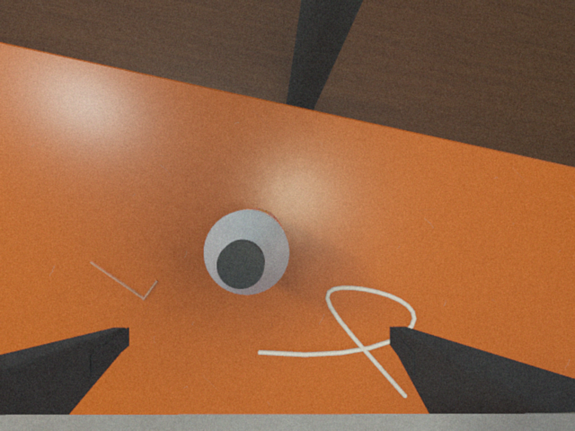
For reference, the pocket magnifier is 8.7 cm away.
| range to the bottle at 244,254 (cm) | 20 |
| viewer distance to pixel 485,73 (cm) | 107.8 |
